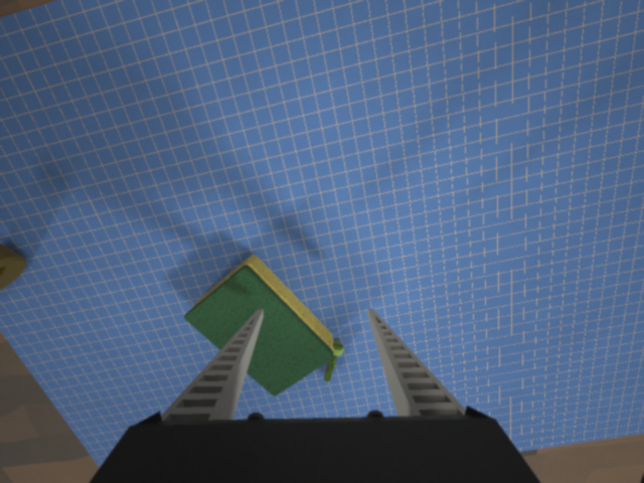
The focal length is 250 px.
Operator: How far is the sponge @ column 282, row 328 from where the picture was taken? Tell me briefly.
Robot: The depth is 0.171 m.
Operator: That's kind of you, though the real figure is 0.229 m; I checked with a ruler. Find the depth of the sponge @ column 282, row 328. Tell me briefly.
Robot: That's given as 0.229 m.
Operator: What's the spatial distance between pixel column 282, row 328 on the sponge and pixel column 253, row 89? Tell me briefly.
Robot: I get 0.206 m.
